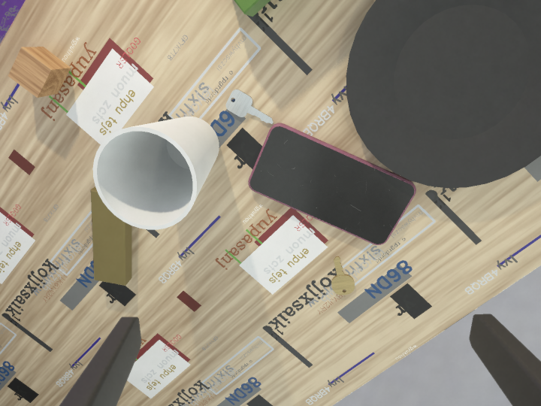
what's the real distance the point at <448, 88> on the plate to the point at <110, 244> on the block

0.354m

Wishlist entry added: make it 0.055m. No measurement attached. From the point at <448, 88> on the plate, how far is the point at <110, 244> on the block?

0.354m

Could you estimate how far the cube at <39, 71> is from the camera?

0.365m

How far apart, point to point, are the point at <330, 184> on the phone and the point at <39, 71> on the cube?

0.276m

